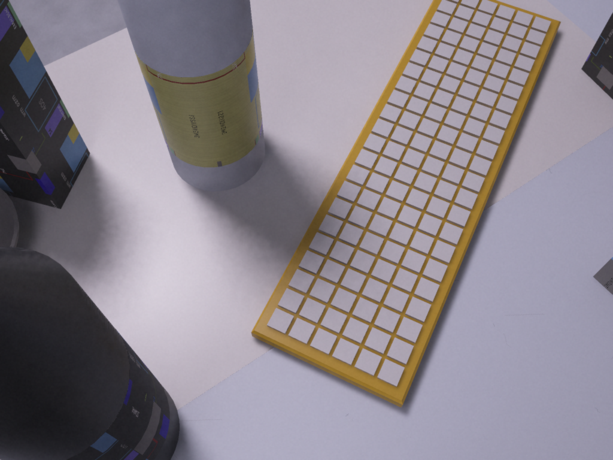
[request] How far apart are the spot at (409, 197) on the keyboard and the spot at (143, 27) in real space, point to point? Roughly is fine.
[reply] Roughly 0.27m in a straight line.
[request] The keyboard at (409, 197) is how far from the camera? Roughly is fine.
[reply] I'd say 0.56m.
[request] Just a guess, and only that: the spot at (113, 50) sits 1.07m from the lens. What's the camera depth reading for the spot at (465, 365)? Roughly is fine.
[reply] 0.51m from the camera.
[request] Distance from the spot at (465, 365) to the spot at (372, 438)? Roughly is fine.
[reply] Straight line: 0.09m.
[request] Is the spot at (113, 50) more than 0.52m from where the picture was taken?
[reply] yep
